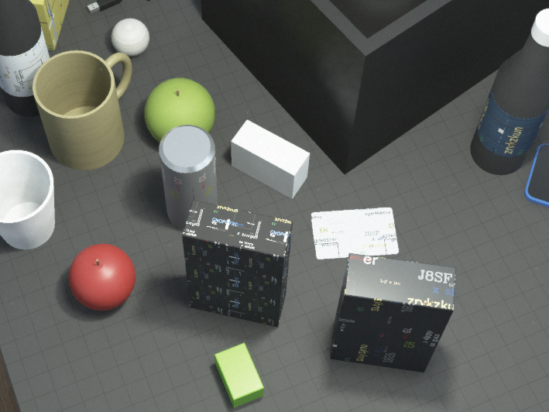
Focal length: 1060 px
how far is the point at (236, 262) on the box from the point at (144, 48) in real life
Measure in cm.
35.3 centimetres
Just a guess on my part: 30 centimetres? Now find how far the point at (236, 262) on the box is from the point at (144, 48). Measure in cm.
35.3 centimetres
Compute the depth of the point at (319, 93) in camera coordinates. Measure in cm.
107.8 centimetres
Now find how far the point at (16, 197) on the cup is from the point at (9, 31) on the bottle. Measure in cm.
17.7 centimetres
